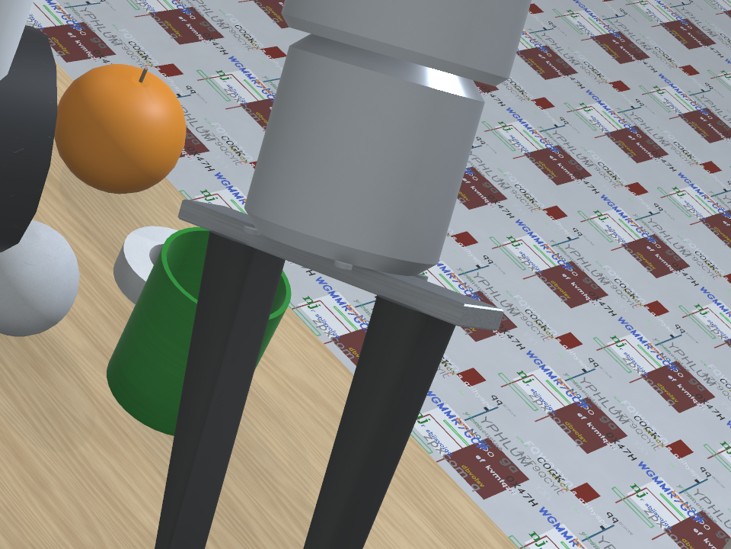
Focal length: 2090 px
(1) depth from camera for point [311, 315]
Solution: 269.3cm
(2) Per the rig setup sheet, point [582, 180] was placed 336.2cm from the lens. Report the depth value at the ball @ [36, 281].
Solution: 119.5cm
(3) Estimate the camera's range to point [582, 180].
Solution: 336.2cm
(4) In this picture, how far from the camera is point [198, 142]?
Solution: 298.9cm
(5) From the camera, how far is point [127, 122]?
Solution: 133.3cm
